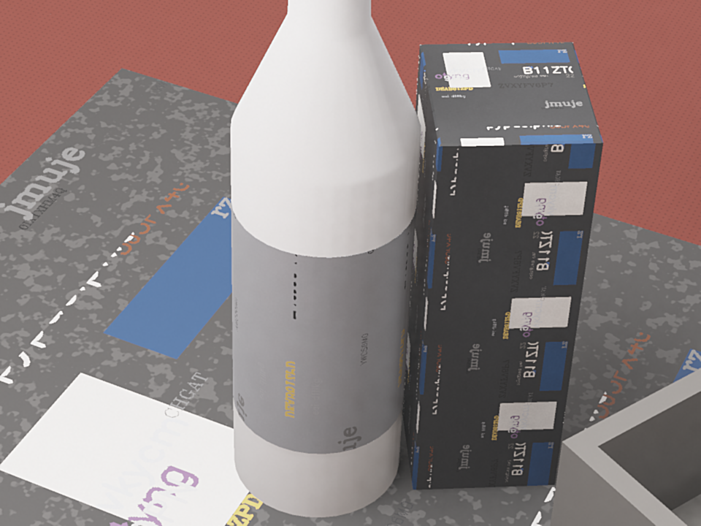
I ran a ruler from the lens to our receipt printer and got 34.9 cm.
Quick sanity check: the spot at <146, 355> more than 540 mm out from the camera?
Yep.
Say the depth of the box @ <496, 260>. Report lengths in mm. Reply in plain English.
Maybe 786 mm.
